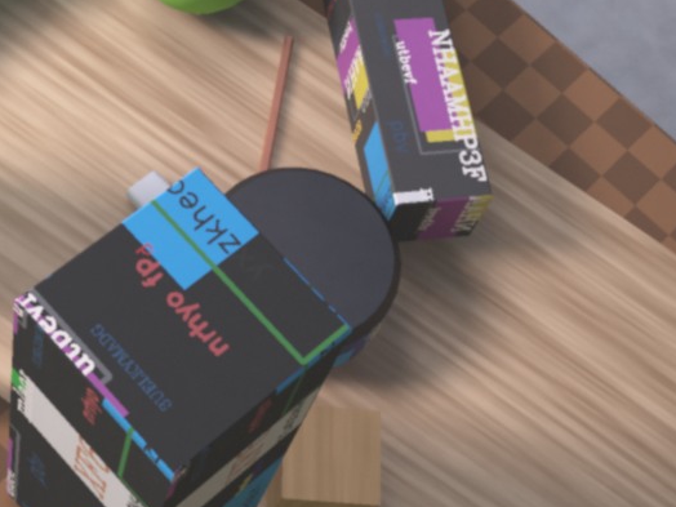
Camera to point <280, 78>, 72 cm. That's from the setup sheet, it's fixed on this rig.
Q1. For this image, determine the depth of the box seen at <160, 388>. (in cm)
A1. 44.8

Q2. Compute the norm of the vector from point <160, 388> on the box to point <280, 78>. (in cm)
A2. 29.7

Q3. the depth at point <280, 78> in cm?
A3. 72

